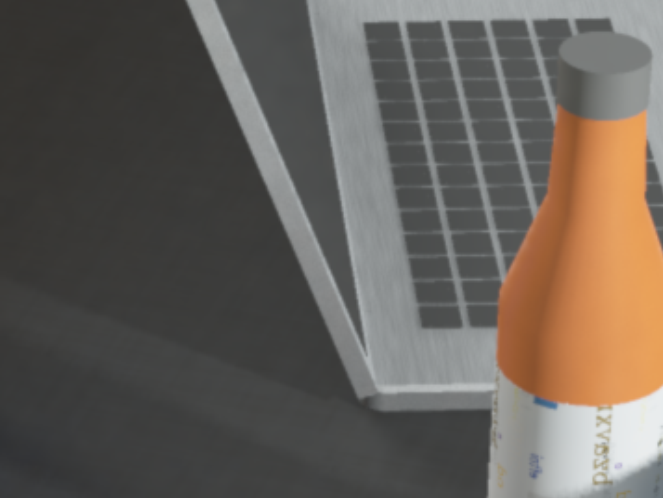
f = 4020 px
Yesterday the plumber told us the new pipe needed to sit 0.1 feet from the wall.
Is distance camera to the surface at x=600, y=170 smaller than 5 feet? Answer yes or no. Yes
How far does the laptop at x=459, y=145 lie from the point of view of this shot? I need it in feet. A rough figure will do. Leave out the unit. 6
